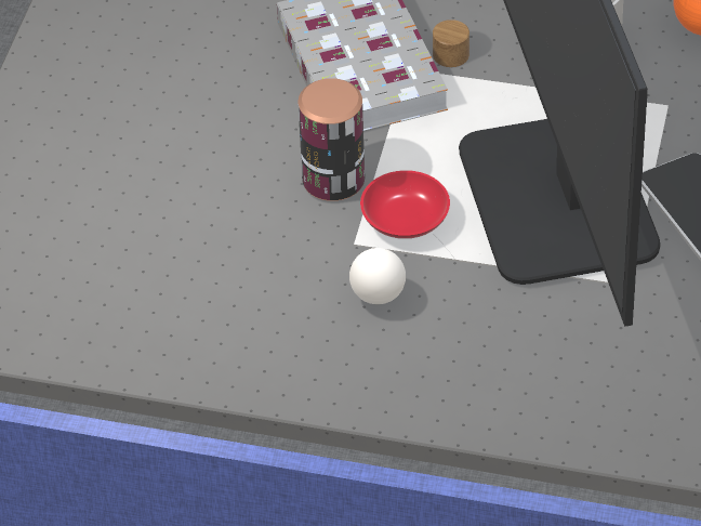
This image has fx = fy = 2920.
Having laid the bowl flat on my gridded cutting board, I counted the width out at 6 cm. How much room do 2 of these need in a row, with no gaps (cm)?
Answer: 12 cm
